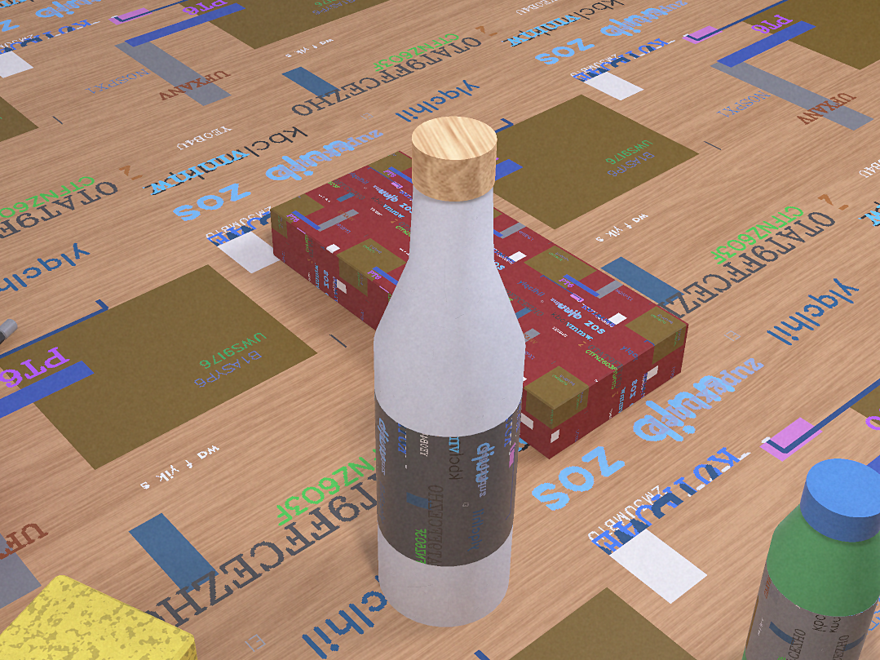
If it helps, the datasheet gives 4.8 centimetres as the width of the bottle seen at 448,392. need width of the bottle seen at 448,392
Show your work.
Physical size ≈ 4.8 cm, as given
Answer: 4.8 cm
